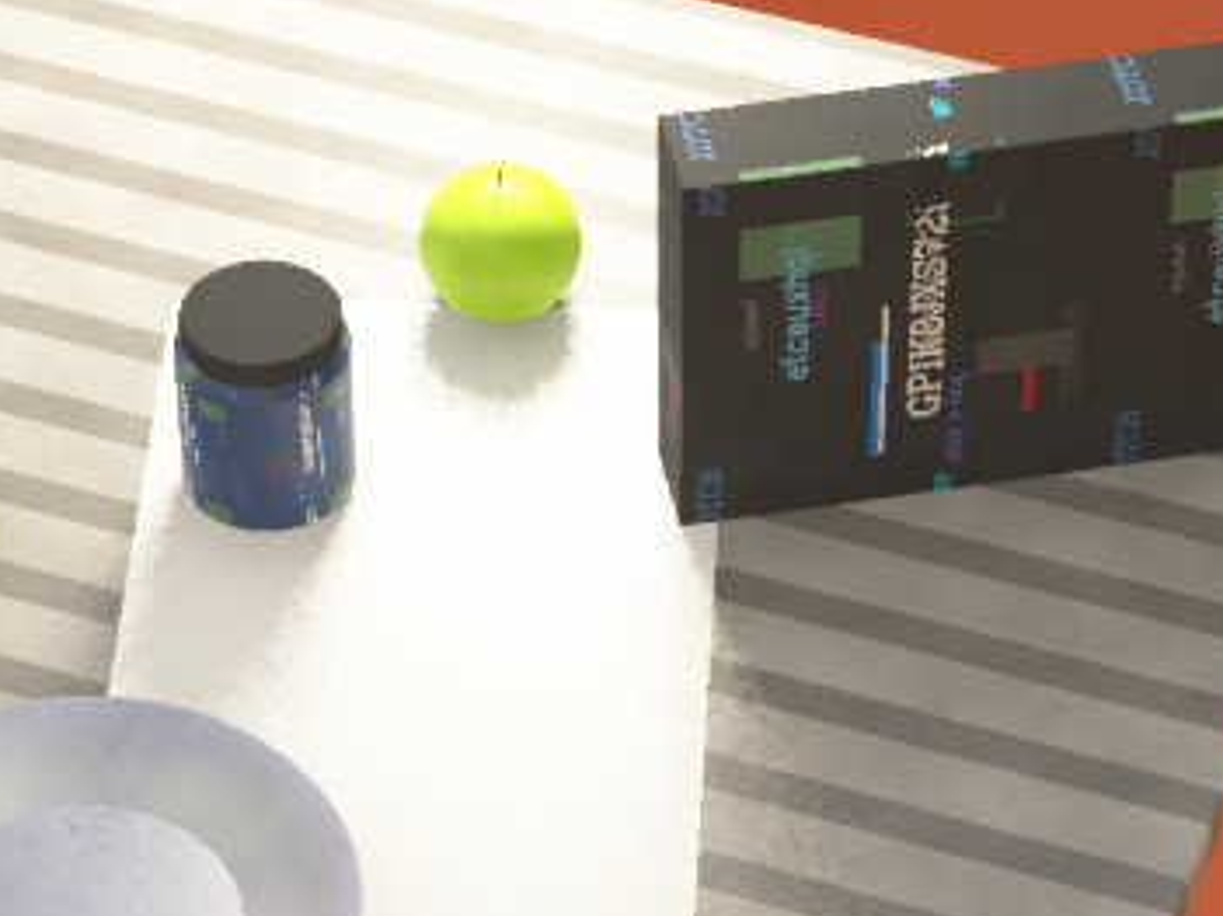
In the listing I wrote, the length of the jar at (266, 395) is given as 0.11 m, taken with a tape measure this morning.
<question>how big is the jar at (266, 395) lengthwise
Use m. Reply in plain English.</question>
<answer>It's 0.11 m long.</answer>
